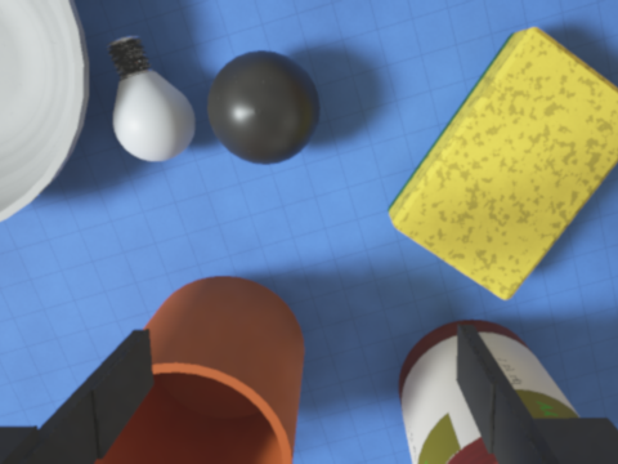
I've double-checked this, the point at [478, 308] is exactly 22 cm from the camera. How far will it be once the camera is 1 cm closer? Going by the figure you gave, it's 21 cm.
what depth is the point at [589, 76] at That's 17.6 cm.
